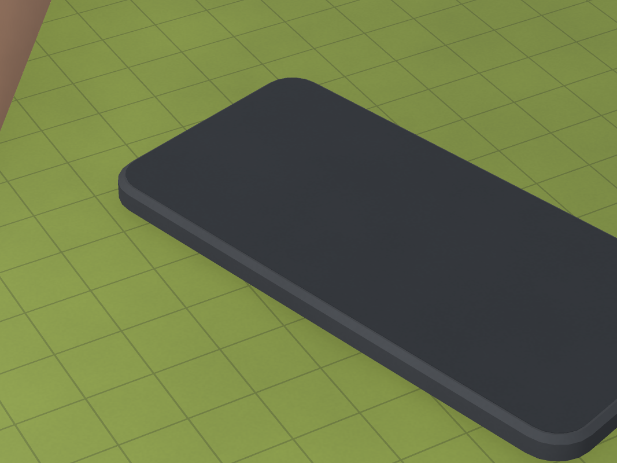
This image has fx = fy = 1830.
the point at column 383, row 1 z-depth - 56 centimetres
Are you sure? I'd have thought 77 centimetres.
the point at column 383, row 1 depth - 56 centimetres
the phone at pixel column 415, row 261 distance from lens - 45 centimetres
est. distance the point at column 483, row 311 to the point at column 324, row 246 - 4 centimetres
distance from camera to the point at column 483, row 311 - 43 centimetres
